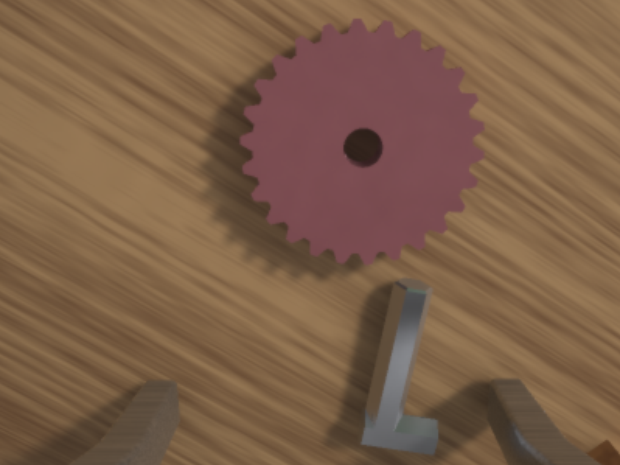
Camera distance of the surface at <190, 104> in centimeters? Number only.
11.4

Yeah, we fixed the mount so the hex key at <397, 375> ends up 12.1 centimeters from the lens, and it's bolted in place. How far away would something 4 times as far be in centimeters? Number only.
48.4

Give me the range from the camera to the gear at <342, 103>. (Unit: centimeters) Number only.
10.5

